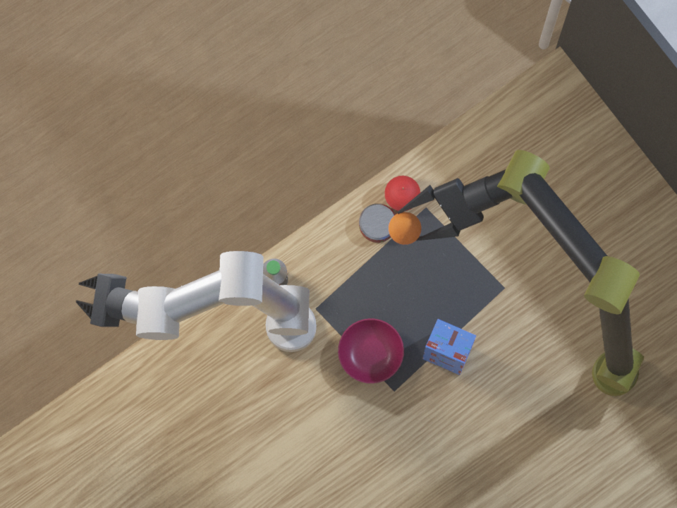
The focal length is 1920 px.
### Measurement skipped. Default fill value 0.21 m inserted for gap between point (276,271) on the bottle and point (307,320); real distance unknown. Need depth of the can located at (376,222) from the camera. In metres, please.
roughly 4.32 m

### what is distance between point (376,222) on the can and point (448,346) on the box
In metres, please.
roughly 0.36 m

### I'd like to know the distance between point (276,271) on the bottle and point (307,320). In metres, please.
roughly 0.16 m

